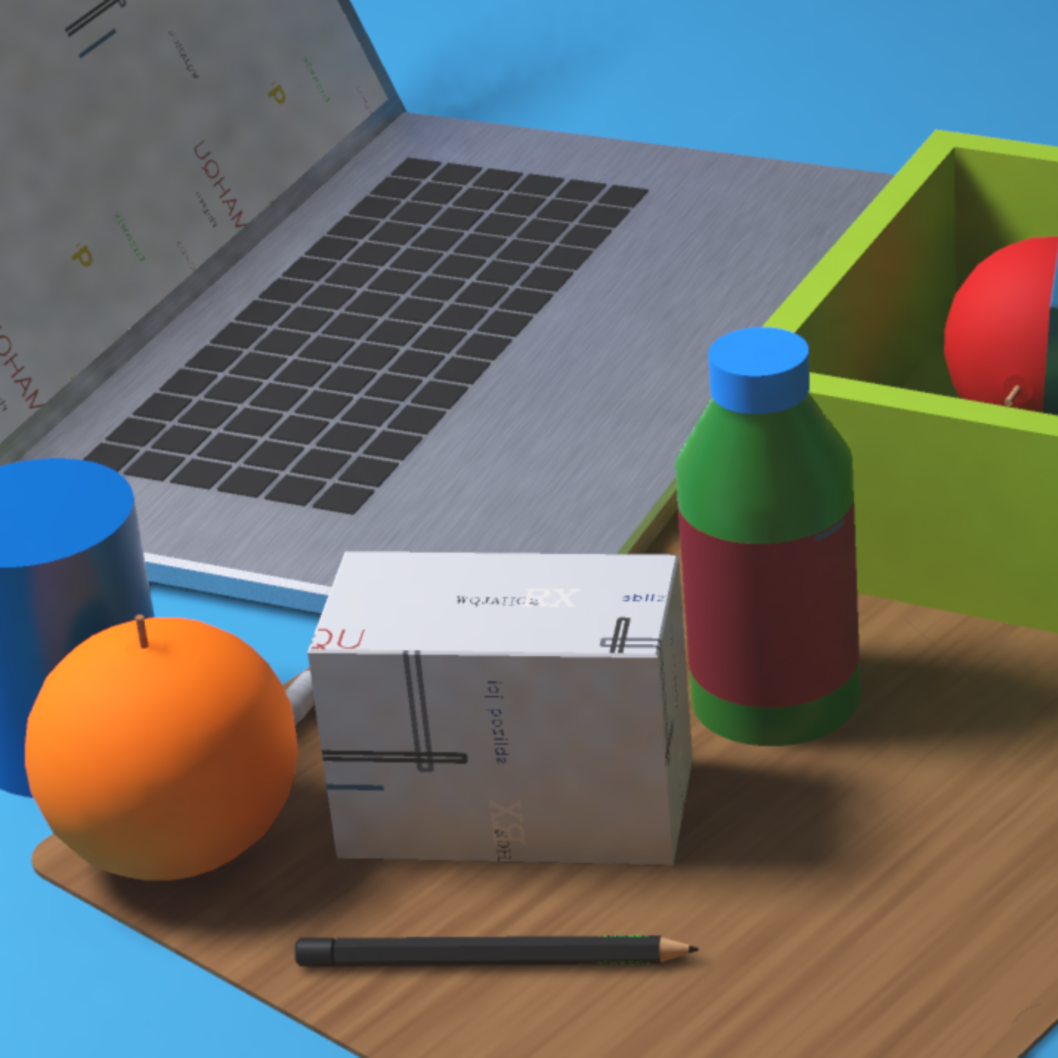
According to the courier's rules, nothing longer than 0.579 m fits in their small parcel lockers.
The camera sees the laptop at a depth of 1.269 m.
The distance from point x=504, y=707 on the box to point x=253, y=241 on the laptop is 0.416 m.
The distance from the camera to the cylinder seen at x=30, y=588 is 0.94 m.
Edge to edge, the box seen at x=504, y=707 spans 0.111 m.
